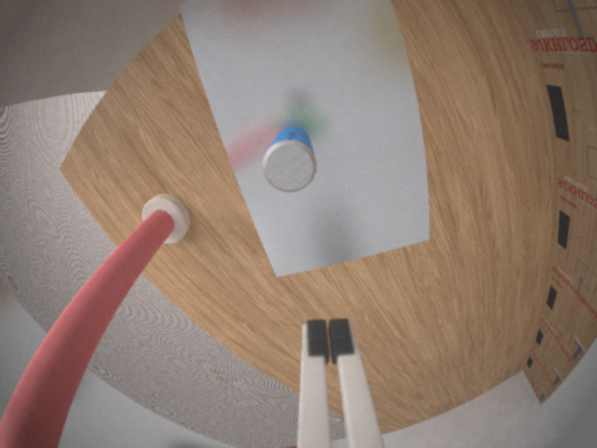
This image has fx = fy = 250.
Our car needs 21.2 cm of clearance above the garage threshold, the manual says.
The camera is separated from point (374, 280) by 47.3 cm.
